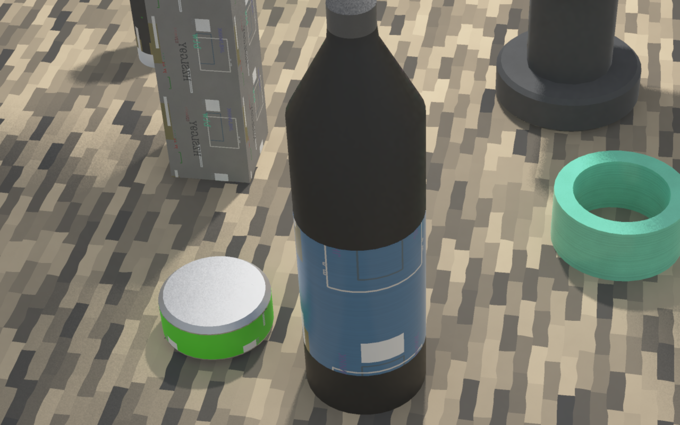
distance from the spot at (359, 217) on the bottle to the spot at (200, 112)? ~32.4 cm
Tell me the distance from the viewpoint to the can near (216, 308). ~99.4 cm
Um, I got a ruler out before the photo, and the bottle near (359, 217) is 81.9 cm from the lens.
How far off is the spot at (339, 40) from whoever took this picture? ~77.4 cm
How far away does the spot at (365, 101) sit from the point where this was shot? ~78.2 cm
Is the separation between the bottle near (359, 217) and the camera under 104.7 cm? yes
